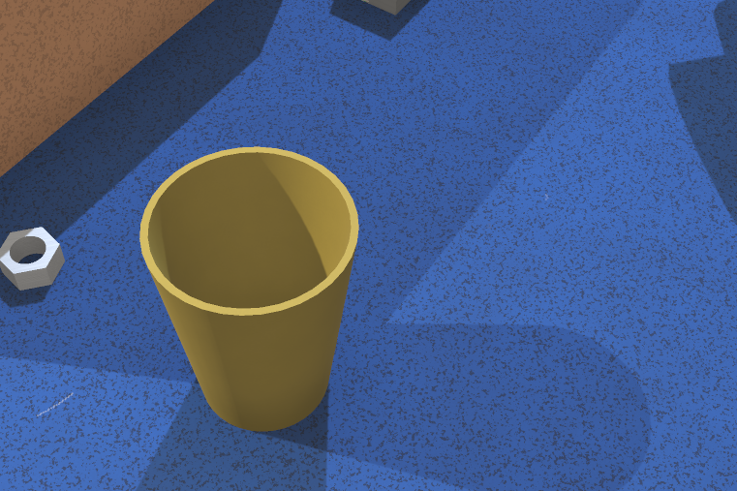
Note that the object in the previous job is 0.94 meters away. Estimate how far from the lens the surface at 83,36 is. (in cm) 57.4
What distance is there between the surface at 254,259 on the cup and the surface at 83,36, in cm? 17.9
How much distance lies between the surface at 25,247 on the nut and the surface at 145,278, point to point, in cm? 6.1
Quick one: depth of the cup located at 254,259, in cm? 48.1
